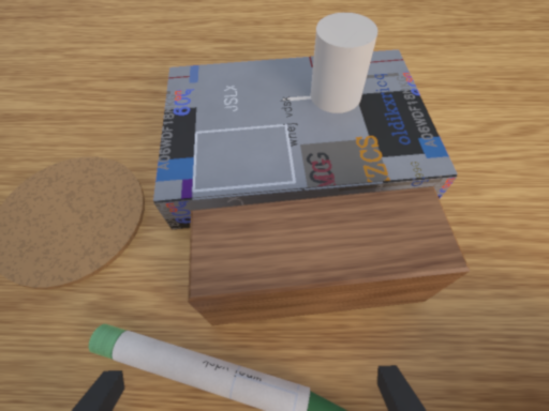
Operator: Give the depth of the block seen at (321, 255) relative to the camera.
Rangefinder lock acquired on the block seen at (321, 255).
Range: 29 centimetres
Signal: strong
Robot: 29 centimetres.
